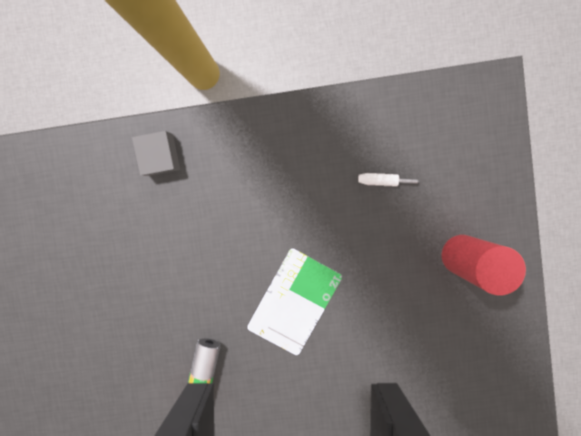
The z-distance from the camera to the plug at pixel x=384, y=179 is 34.3 centimetres.
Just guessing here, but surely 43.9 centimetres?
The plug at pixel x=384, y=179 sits 34.3 centimetres from the camera.
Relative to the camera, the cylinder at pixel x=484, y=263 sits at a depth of 29 centimetres.
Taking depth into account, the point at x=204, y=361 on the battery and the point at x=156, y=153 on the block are 18.4 centimetres apart.
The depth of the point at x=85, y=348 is 36.9 centimetres.
